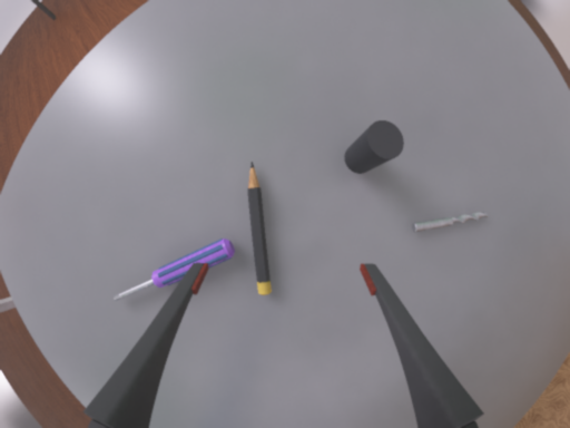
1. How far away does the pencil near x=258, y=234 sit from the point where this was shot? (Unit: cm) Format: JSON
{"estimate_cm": 18.1}
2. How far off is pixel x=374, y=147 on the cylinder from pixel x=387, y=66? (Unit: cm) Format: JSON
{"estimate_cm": 13.3}
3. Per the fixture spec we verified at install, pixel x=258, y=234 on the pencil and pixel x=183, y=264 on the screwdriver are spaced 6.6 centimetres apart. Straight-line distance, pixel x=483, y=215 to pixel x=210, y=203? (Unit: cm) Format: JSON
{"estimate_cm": 26.9}
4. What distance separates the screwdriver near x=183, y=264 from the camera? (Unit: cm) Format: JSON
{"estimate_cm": 17.4}
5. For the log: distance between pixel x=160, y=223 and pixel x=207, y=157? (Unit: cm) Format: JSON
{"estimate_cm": 7.1}
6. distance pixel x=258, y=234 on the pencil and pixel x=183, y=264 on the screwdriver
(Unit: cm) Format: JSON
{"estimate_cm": 6.6}
